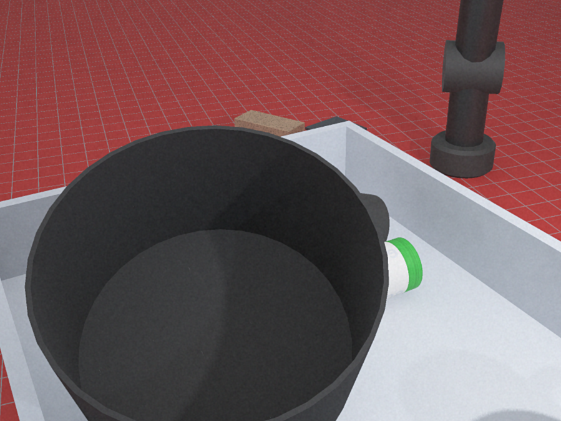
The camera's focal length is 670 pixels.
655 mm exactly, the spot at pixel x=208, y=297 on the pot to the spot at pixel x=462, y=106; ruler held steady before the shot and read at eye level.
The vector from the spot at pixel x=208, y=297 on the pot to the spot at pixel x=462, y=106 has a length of 655 mm.
